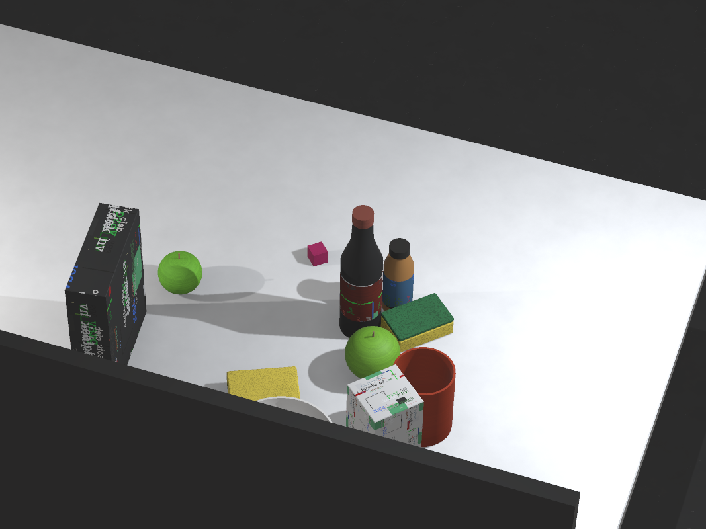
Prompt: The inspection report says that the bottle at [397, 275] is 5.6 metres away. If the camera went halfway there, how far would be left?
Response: 2.8 metres

